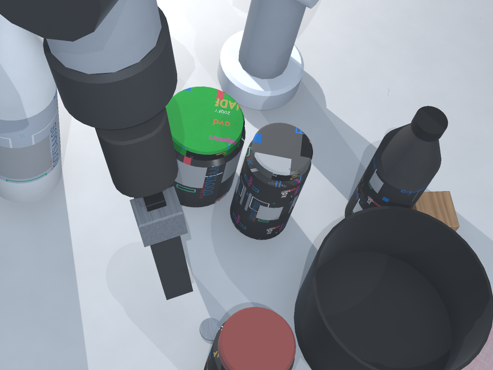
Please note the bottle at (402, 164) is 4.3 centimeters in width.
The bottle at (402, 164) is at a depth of 56.5 centimeters.
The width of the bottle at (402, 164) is 4.3 centimeters.
